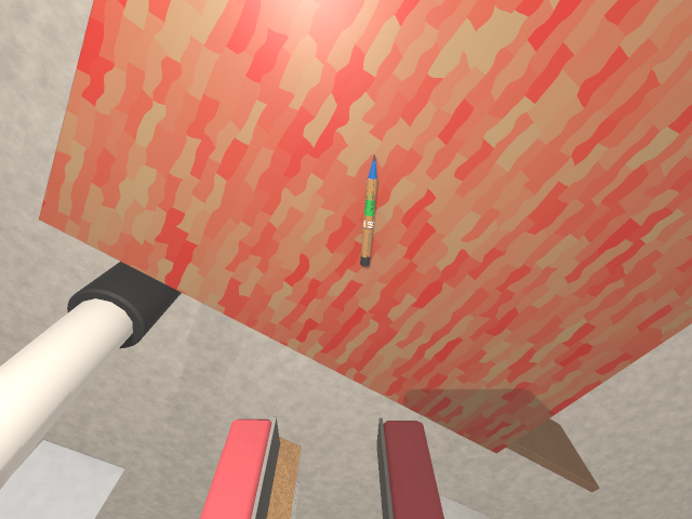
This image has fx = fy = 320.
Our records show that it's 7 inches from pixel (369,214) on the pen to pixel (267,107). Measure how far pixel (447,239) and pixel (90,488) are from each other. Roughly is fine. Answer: 135 inches
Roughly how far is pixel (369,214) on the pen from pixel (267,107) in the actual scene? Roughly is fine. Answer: 7 inches
